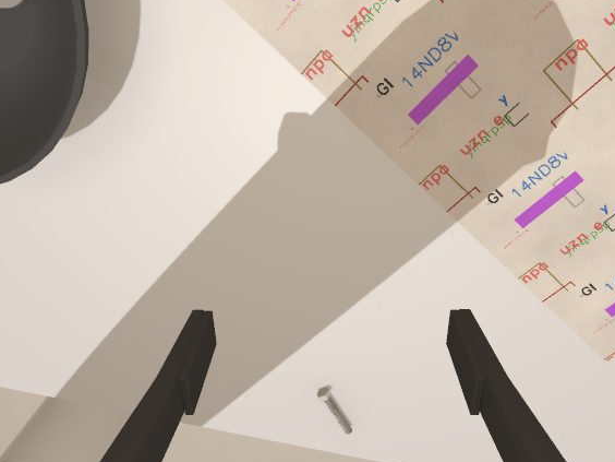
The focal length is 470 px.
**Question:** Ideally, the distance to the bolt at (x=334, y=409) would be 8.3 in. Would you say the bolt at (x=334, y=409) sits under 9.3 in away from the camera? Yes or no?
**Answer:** no

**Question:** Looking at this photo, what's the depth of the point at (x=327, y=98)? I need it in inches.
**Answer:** approx. 8.6 in

